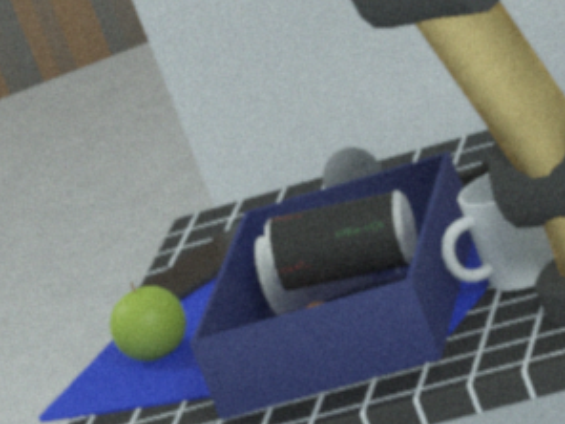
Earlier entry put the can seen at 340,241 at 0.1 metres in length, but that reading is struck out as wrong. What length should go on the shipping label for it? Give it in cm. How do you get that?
Distance from the camera ≈ 338.4 cm
Edges: (267, 257), (415, 226)
Apparent size = √((415 − 267)² + (257 − 226)²) = 151 px
Focal length ≈ 3900 px
Real size = distance from the camera × apparent size ÷ focal length = 338.4 × 151 ÷ 3900 = 13.1 cm
